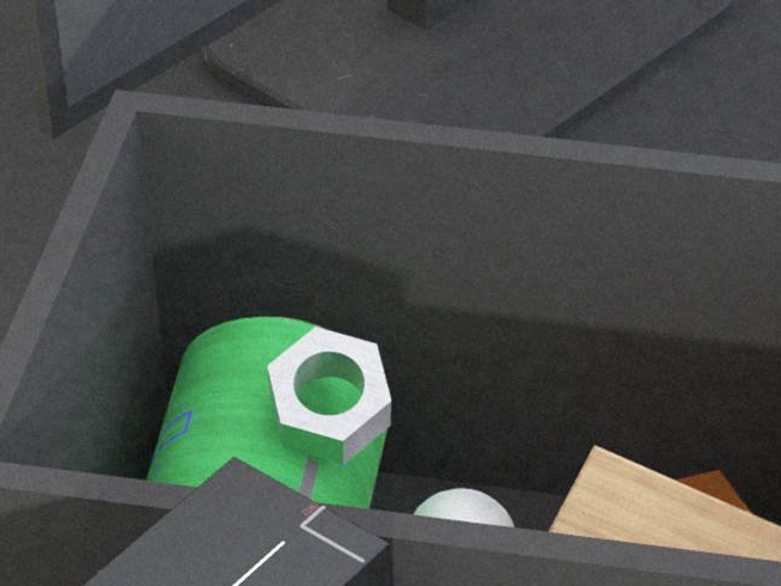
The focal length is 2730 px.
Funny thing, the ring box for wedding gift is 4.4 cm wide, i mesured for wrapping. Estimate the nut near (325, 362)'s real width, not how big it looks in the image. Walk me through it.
Depth ≈ 93.5 cm
Edge pixels: (274, 408), (385, 383)
Apparent span = √((385 − 274)² + (408 − 383)²) = 114 px
Real span = depth × apparent span ÷ focal length = 93.5 × 114 ÷ 2730 = 3.9 cm
